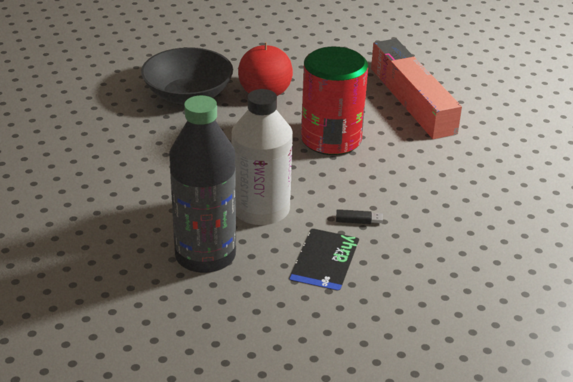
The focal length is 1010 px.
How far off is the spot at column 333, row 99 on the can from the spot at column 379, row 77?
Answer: about 21.1 cm
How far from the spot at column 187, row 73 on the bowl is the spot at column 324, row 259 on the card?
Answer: about 39.7 cm
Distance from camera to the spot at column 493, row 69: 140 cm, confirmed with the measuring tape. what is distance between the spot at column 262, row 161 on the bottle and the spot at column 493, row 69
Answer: about 48 cm
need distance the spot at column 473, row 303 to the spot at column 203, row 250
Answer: about 28 cm
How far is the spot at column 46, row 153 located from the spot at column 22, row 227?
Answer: about 14.1 cm
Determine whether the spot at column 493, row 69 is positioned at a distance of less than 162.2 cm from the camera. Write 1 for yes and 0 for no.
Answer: 1
